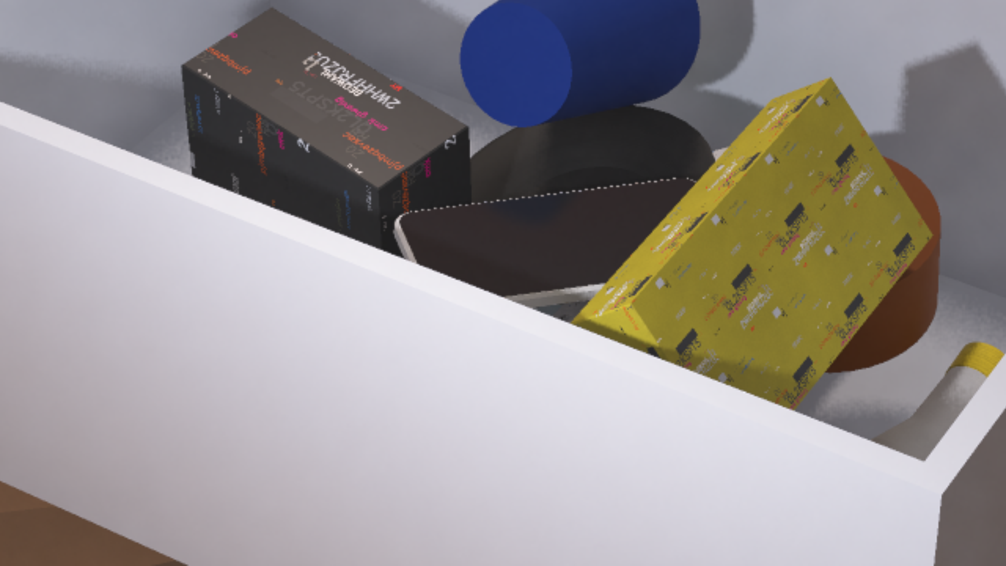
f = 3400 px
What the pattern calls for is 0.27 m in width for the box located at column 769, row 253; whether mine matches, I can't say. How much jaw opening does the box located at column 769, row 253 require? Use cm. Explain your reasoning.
Depth ~ 150.7 cm
Endpoints: (689, 190), (850, 335)
Apparent size = sqrt((850 - 689)**2 + (335 - 190)**2) = 217 px
True size = depth * apparent size / focal length = 150.7 * 217 / 3400 = 9.6 cm
